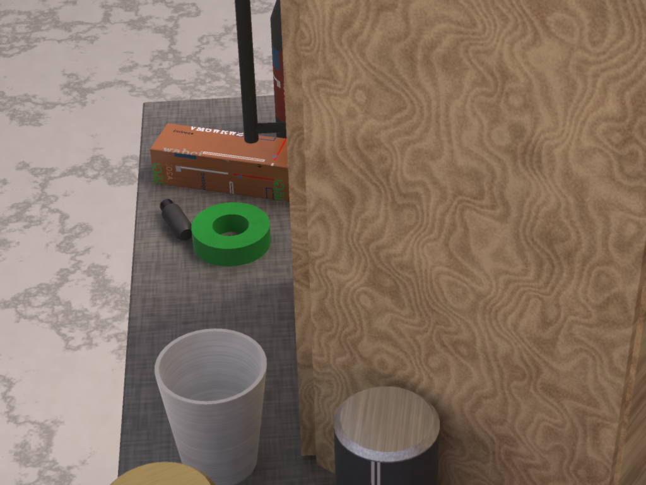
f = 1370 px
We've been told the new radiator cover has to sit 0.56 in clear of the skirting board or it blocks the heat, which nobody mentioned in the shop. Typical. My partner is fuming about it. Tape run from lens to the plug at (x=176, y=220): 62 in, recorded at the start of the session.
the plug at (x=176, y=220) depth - 62 in.
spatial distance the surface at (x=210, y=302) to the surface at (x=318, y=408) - 11 in.
